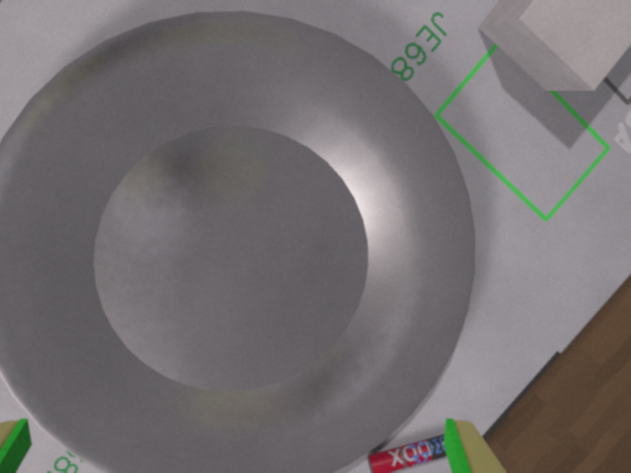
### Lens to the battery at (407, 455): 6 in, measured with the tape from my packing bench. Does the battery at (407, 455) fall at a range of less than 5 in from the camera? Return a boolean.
False

